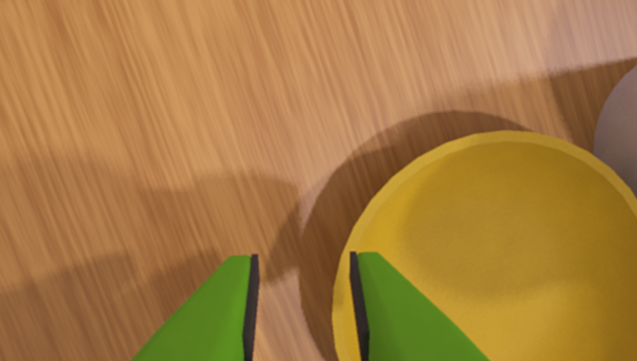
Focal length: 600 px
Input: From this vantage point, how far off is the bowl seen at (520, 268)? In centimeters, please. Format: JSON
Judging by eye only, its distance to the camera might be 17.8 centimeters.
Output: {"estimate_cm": 19.6}
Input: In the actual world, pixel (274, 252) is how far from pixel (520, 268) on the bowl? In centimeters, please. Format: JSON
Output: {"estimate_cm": 8.1}
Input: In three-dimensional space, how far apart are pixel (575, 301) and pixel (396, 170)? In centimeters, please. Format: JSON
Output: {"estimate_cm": 7.3}
